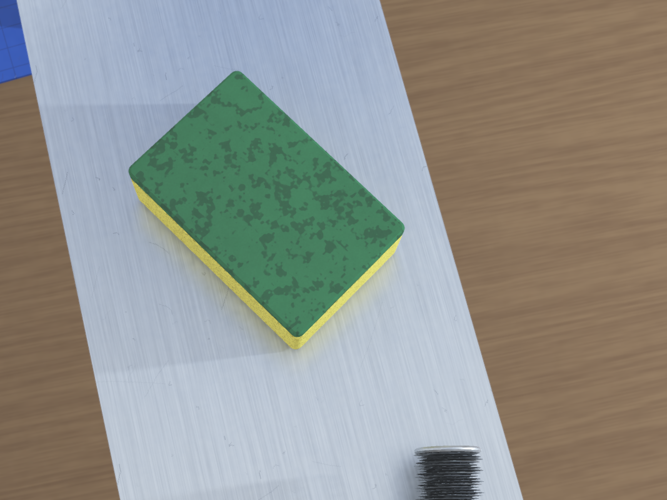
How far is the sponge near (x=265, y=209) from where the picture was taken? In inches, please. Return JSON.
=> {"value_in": 17.4}
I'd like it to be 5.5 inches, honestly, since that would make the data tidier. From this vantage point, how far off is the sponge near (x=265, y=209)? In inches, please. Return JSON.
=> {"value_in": 17.4}
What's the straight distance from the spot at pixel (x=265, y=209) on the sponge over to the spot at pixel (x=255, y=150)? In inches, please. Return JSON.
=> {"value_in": 0.9}
